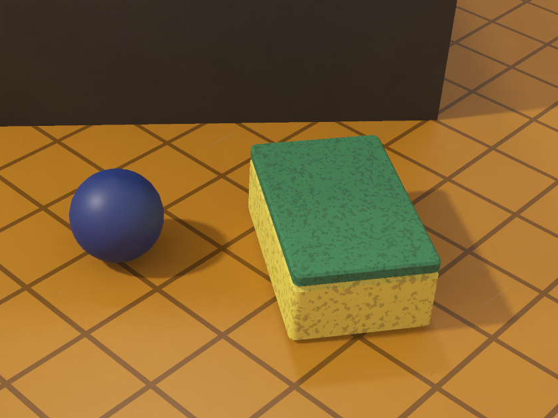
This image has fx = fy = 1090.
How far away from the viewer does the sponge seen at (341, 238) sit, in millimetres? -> 429 mm or so.
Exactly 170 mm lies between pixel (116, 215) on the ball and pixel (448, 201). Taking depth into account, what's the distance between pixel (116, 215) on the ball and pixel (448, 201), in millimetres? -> It comes to 170 mm.
